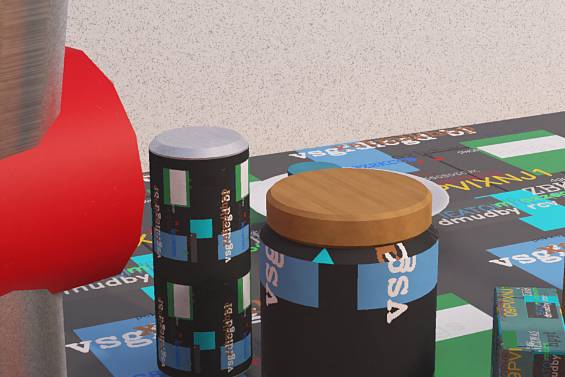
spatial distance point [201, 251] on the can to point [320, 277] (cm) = 15
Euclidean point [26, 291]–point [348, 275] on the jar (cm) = 13
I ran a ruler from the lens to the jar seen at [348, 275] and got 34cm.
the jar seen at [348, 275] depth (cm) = 34
